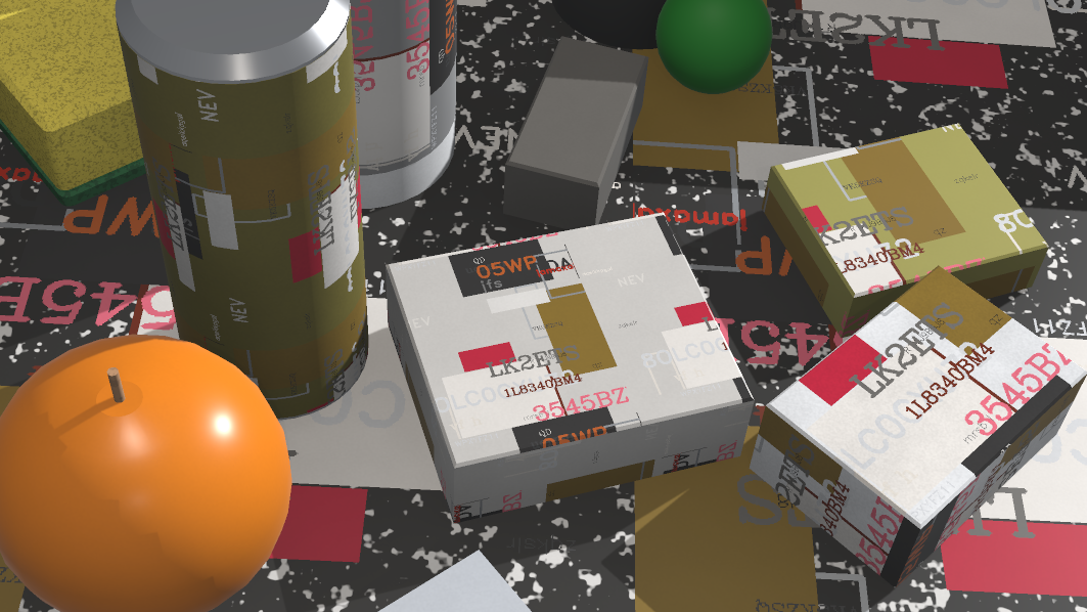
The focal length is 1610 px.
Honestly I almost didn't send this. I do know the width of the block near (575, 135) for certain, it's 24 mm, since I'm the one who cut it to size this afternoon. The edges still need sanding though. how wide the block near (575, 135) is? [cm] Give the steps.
Actual size = 2.4 cm, as given
So the width is 2.4 cm.
